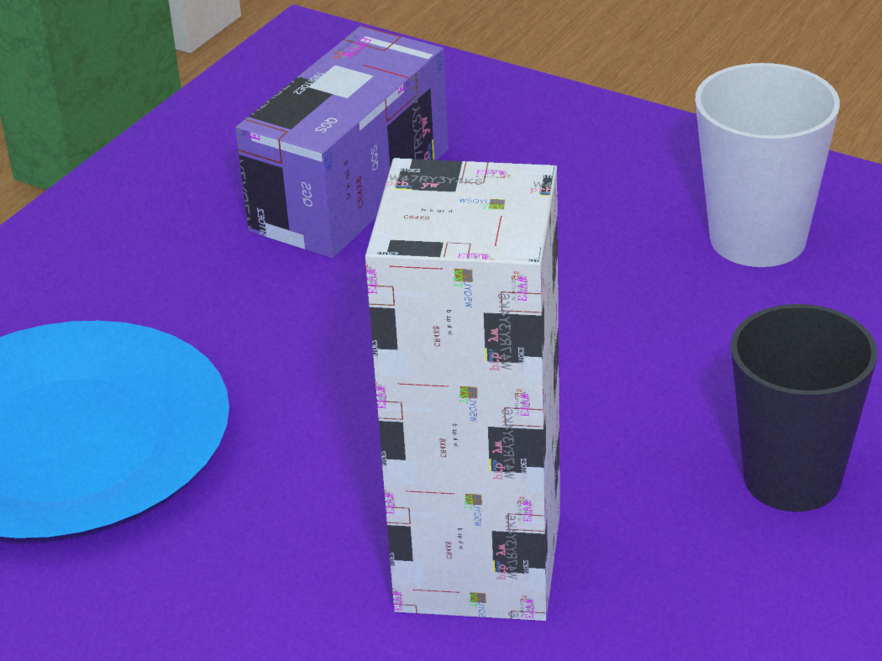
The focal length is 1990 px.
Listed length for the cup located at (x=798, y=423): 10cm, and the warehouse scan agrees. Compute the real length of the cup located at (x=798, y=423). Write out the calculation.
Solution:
Real span ~ 10.0 cm, as given
Answer: 10.0 cm
